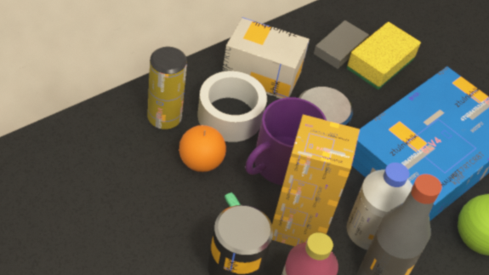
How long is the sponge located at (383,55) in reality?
Around 4.3 inches long.
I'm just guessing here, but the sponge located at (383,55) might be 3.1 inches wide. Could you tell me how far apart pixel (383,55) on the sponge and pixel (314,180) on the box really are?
My estimate is 15.3 inches.
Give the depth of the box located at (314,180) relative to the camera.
Its depth is about 41.5 inches.
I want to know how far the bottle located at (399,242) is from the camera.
40.2 inches from the camera.
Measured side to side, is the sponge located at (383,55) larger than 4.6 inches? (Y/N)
N
